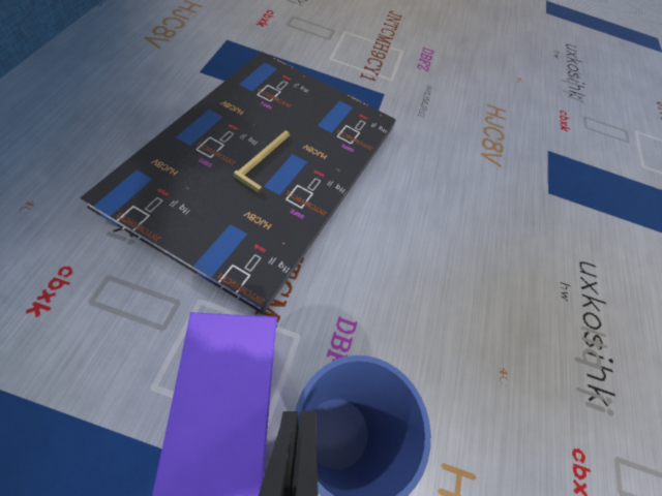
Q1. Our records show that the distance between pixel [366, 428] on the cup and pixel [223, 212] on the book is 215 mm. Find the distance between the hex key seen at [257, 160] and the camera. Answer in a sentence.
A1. That's 355 mm.

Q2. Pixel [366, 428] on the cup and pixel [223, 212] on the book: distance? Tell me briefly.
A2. 215 mm

